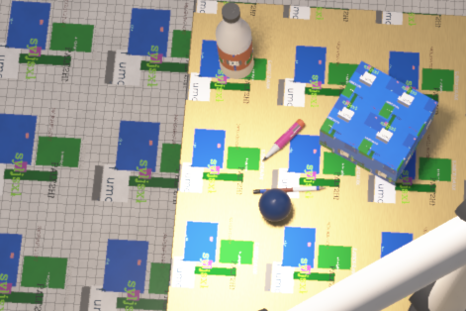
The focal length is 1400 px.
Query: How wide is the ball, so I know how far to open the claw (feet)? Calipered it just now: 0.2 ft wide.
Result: 0.2 ft, as you mentioned.
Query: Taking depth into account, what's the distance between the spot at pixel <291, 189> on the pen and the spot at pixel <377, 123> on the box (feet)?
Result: It comes to 0.7 ft.
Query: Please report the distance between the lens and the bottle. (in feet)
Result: 8.5 ft.
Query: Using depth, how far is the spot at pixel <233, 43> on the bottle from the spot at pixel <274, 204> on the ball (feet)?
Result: I get 1 ft.
